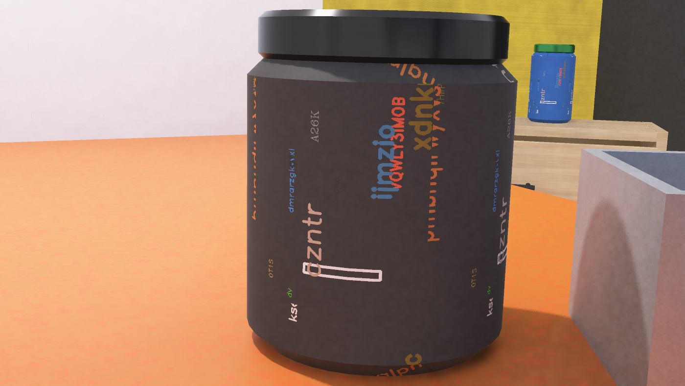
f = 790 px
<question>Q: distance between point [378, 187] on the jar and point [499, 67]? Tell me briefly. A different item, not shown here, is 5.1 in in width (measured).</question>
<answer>~2.2 in</answer>
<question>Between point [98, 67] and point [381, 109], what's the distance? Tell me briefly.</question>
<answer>About 24.3 in, straight-line.</answer>
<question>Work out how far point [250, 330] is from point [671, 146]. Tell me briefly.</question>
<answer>~94.4 in</answer>
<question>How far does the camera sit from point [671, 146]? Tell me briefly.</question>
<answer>95.6 in from the camera.</answer>
